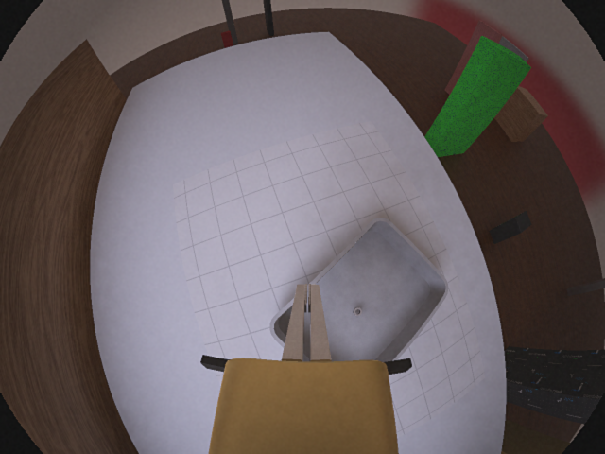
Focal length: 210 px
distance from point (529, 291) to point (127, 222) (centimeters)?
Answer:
221.9
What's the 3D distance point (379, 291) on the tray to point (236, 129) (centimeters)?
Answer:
34.7
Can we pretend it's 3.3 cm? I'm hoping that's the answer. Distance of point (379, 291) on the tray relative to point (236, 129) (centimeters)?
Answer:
34.7
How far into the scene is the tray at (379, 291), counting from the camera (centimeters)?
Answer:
24.9
